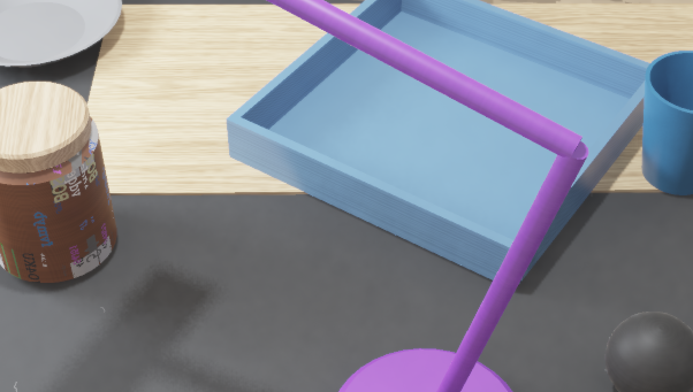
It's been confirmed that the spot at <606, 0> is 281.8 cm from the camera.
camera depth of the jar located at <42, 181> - 84.7 cm
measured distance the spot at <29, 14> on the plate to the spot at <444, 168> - 44 cm
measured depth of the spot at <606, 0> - 281.8 cm
